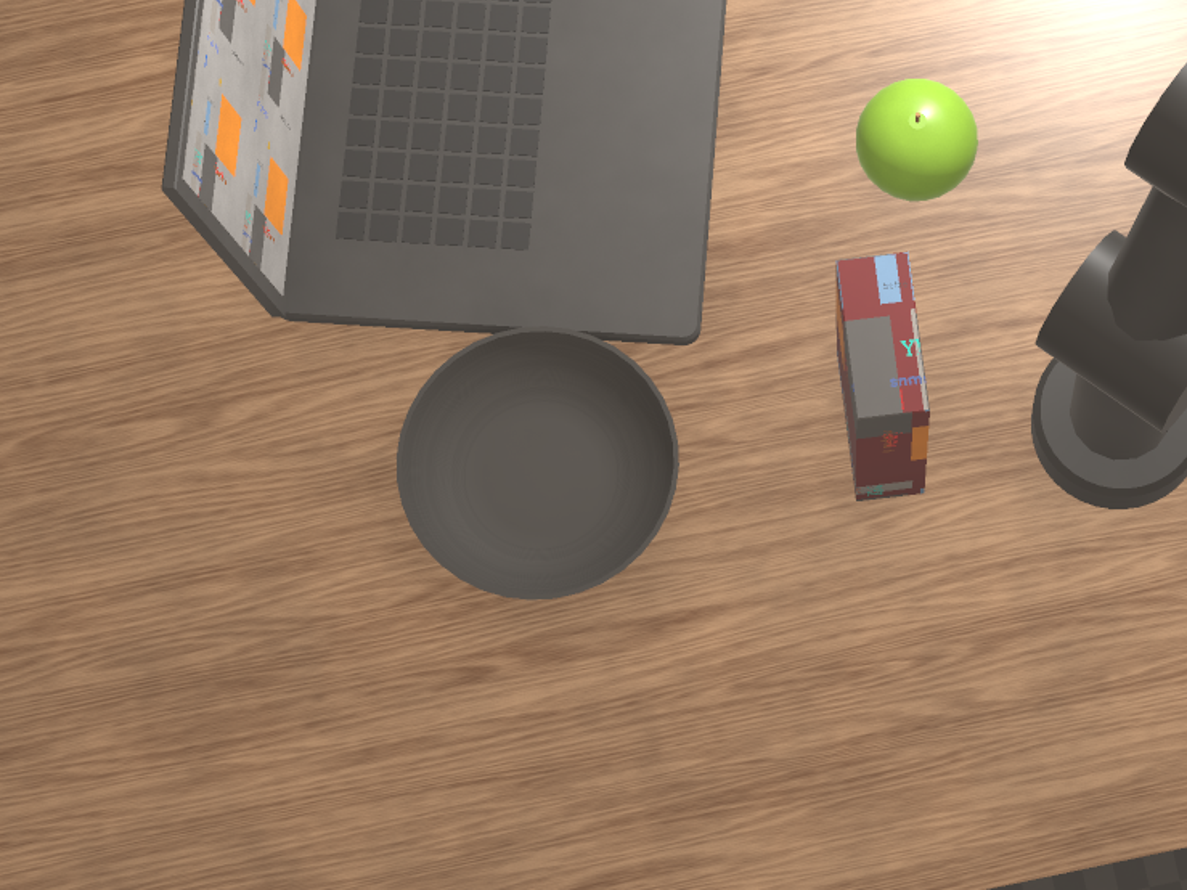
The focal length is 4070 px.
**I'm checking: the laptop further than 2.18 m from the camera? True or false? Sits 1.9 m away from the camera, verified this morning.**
false

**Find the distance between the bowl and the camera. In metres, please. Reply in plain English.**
It's 1.84 m away.

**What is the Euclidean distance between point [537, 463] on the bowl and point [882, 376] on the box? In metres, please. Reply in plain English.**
Straight line: 0.21 m.

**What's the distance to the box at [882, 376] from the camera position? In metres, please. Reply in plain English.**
Depth: 1.71 m.

